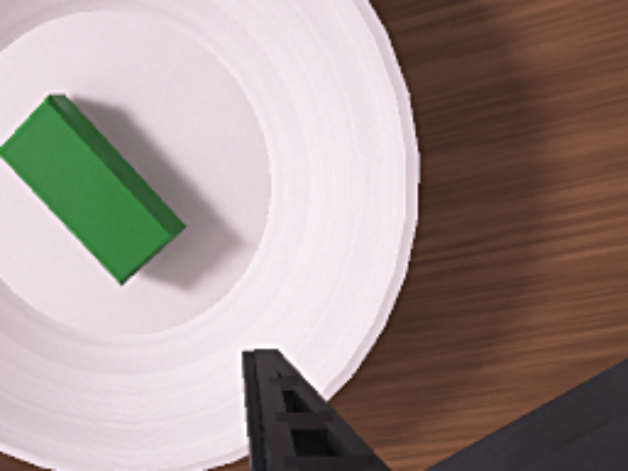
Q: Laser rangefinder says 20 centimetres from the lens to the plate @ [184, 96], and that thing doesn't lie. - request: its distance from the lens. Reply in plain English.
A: It's 20 centimetres.
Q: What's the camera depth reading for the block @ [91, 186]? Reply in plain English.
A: The depth is 19.2 centimetres.
